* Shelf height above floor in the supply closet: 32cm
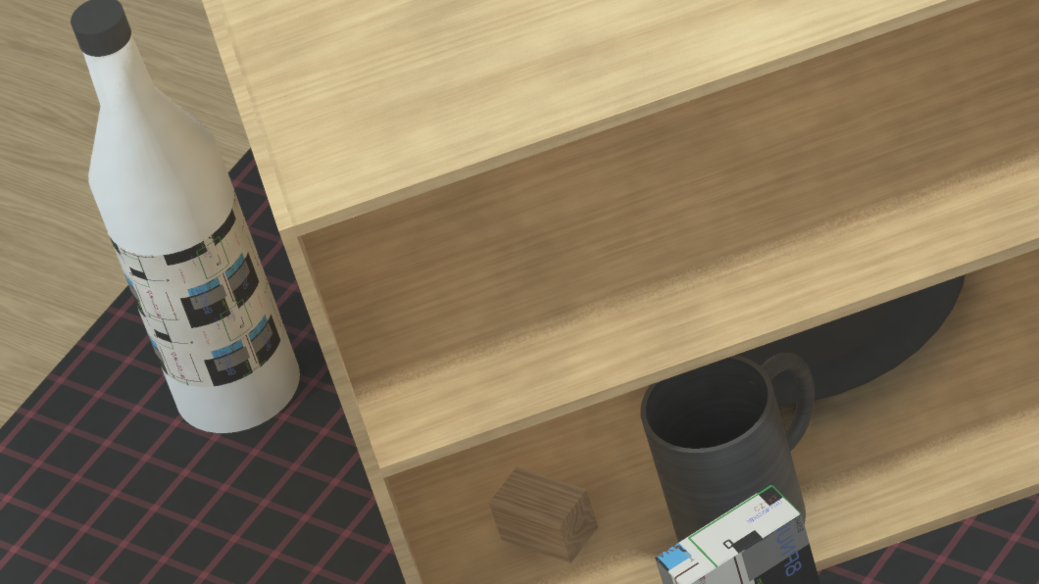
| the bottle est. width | 8cm |
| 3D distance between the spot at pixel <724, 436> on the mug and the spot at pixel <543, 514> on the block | 11cm |
